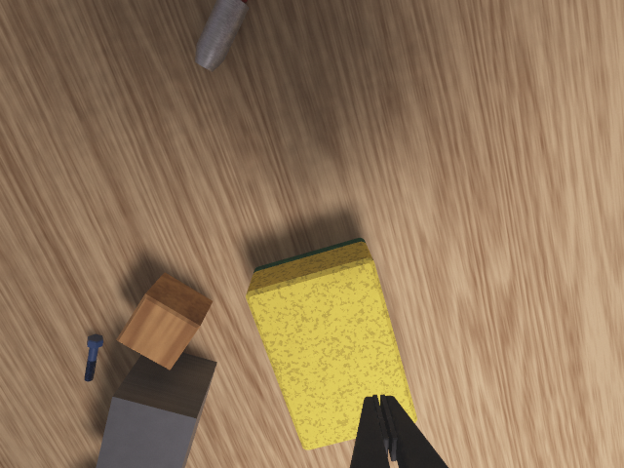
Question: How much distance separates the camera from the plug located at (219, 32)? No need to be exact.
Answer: ~18 cm.

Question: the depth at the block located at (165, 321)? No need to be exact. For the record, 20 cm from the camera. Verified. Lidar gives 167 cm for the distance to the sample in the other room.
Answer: 20 cm.

